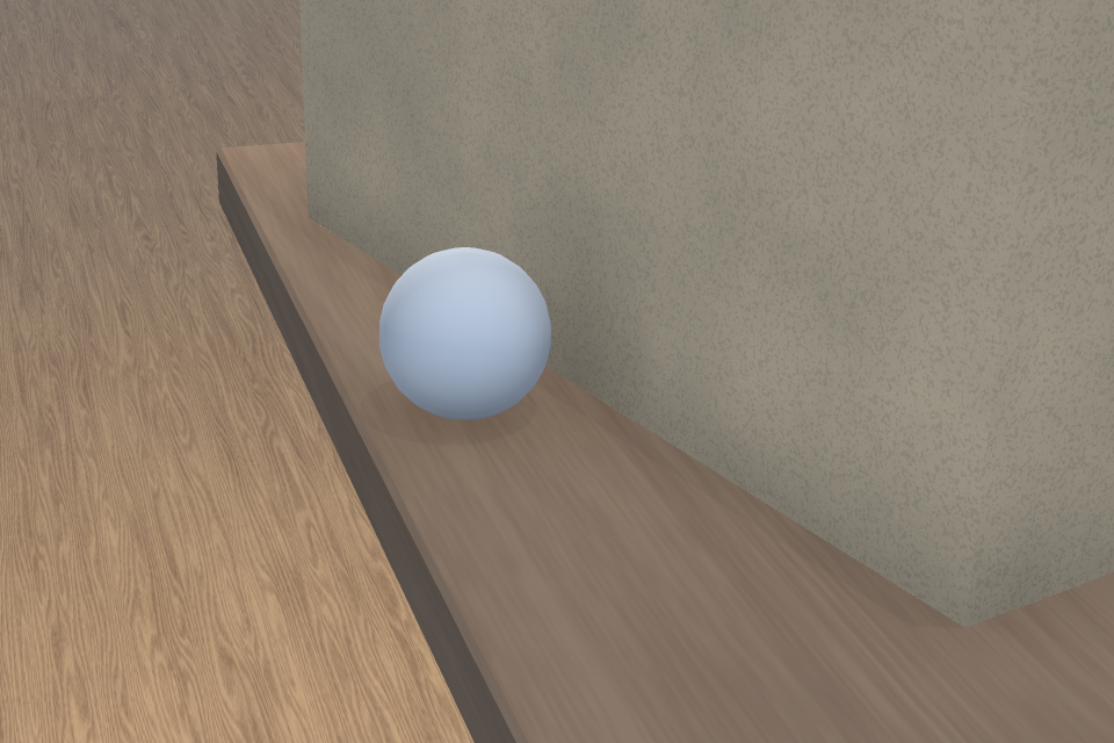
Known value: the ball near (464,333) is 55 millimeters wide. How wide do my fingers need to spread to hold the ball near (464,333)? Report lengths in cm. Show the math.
Real span ≈ 5.5 cm (given)
There's nothing to calculate: the width is 5.5 cm.
